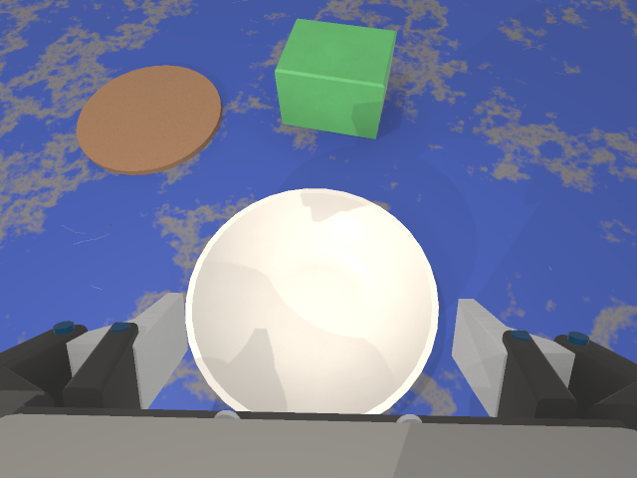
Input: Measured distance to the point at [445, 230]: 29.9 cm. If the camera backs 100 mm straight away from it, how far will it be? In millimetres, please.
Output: 399 mm
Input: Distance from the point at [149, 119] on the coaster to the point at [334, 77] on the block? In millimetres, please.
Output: 188 mm
